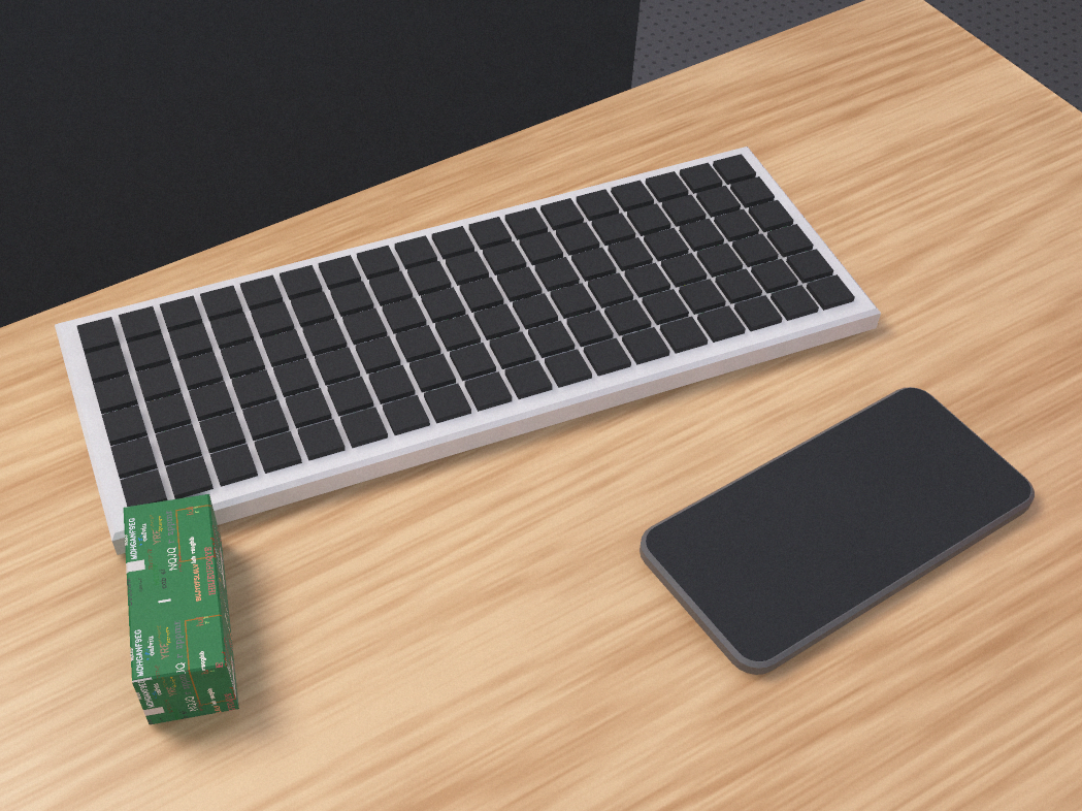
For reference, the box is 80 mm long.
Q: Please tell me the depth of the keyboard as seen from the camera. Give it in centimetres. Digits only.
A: 57.2
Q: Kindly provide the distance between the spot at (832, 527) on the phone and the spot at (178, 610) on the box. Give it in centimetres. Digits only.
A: 24.8
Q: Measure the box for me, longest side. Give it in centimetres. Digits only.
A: 8
